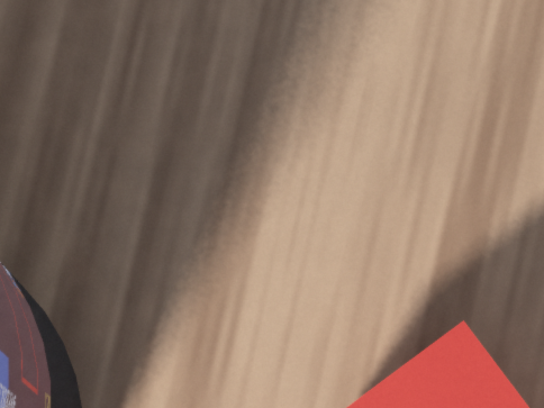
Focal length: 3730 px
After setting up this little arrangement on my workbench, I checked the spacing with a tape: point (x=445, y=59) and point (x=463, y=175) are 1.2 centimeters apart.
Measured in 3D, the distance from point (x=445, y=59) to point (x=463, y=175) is 1.2 centimeters.
